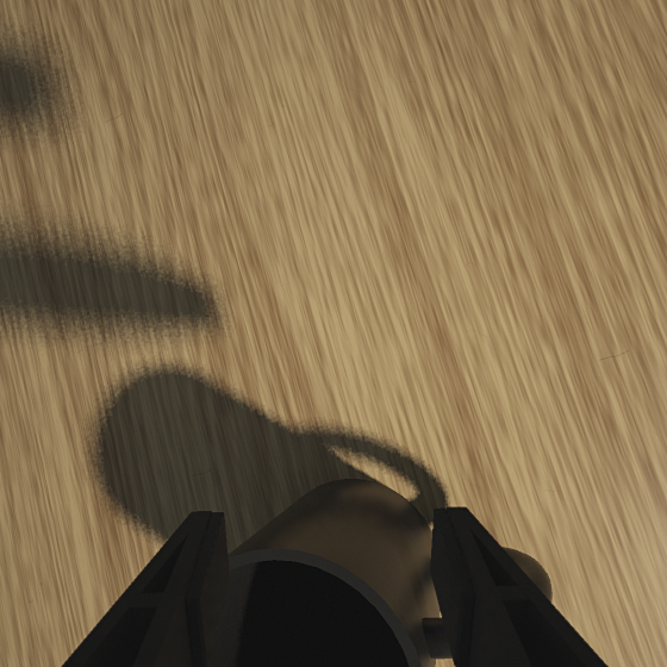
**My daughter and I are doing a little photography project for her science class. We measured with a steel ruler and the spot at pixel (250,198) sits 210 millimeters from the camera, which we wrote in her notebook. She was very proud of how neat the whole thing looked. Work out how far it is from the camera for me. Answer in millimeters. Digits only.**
210

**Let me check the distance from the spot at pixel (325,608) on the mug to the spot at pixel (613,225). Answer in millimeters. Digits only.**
166

